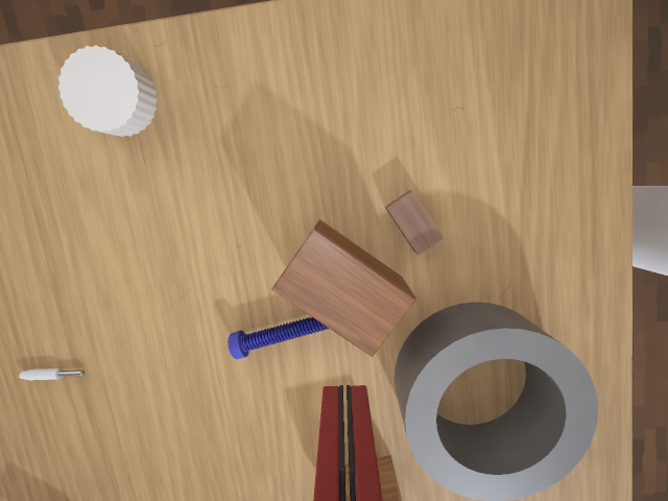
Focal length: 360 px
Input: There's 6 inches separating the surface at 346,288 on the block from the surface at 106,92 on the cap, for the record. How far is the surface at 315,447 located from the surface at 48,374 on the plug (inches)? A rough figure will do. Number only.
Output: 7
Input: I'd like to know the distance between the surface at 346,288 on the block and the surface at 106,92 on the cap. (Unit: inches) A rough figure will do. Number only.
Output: 6
